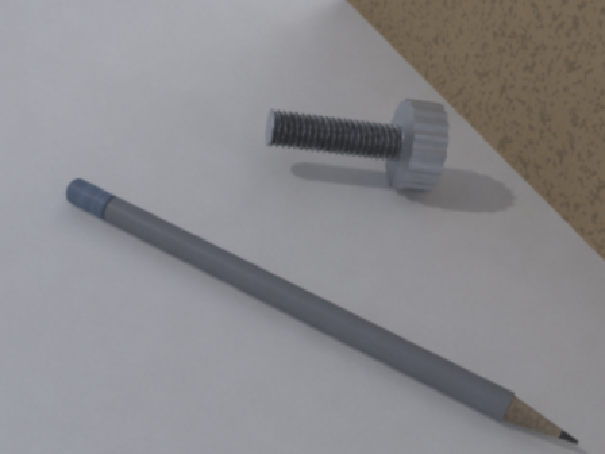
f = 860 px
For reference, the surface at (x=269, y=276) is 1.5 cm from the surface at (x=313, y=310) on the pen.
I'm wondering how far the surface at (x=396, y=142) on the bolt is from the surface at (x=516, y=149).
6.3 cm

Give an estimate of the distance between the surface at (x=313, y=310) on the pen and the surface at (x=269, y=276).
1.5 cm

